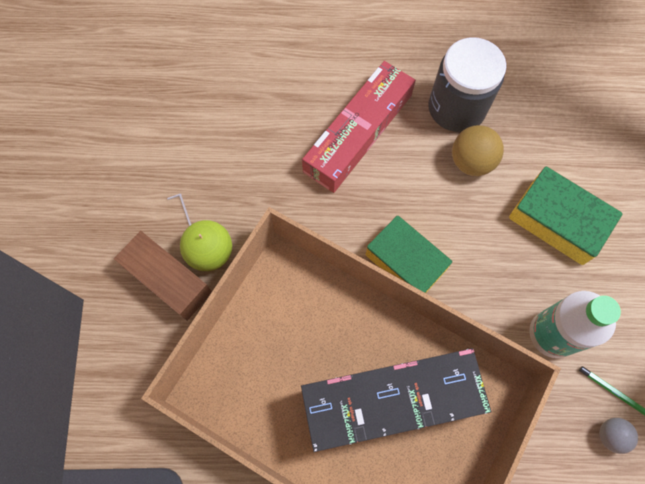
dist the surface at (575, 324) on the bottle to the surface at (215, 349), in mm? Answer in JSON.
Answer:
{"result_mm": 417}
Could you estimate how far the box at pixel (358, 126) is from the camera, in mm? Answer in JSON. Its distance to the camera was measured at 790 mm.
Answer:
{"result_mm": 790}
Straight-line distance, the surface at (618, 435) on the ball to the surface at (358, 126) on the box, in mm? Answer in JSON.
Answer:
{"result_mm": 499}
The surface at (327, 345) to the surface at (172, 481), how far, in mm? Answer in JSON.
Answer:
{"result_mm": 241}
